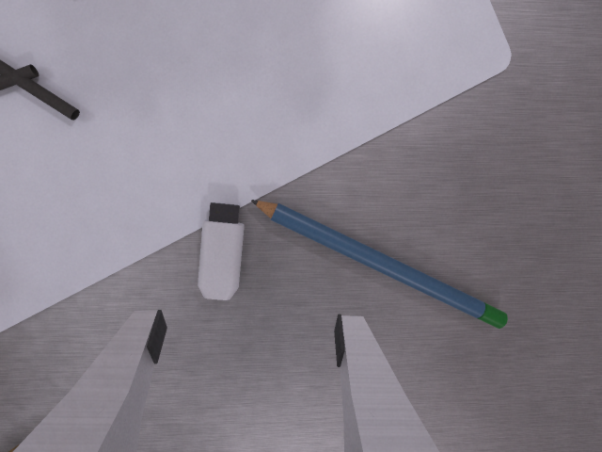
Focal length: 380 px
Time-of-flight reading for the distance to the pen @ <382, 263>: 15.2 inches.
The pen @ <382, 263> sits 15.2 inches from the camera.
